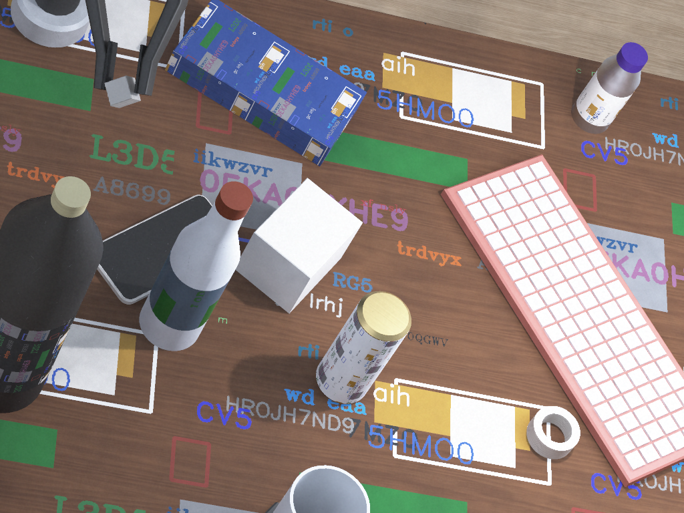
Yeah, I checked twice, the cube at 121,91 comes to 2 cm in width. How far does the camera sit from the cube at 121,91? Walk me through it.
Actual size = 2.0 cm (given)
Edges: (107, 96), (134, 88)
Apparent size = √((134 - 107)² + (96 - 88)²) = 28 px
Focal length ≈ 2450 px
Depth = focal length · actual size / apparent size = 2450 · 2.0 / 28 = 175.0 cm
